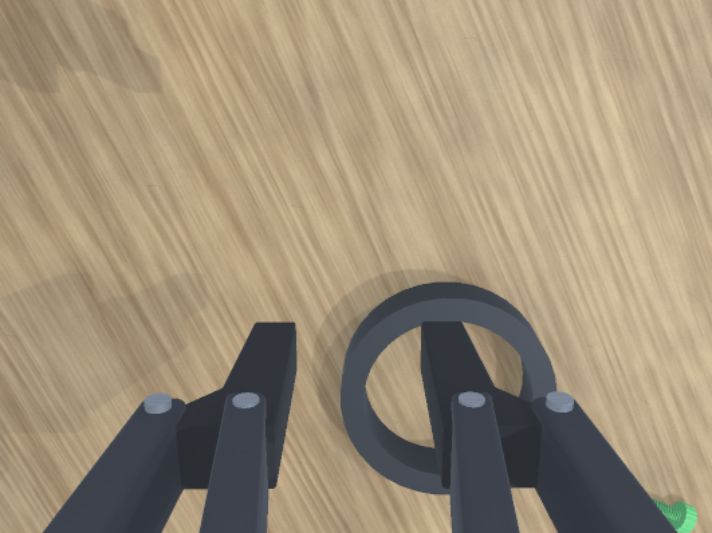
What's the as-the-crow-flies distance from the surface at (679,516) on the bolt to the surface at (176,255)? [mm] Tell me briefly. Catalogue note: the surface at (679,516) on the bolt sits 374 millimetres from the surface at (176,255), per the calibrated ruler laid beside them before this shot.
I'll go with the given 374 millimetres.
